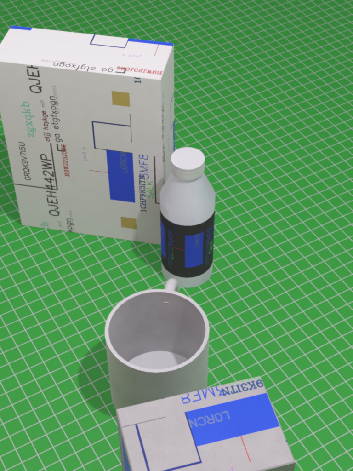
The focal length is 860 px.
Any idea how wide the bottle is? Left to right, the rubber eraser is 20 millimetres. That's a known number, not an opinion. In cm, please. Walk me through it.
Depth ≈ 79.7 cm
Edge pixels: (160, 217), (214, 217)
Span in the image = 214 - 160 = 54 px
Real span = depth · span in the image / focal length = 79.7 · 54 / 860 = 5.0 cm
